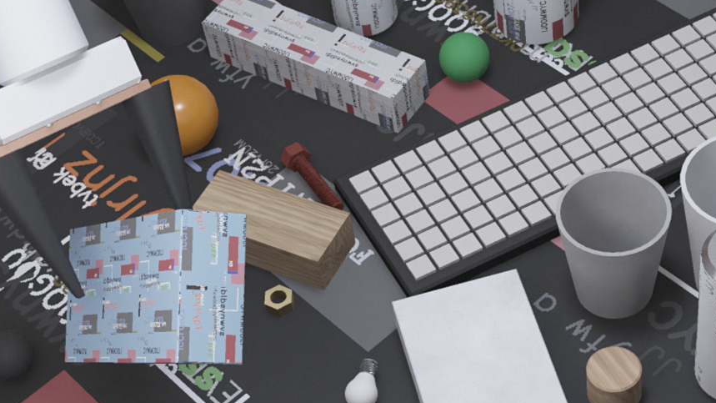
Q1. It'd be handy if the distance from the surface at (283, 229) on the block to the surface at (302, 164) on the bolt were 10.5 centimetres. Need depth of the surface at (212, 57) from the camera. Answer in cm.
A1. 138.1 cm.

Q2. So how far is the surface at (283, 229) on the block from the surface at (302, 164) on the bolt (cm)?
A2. 8.1 cm.

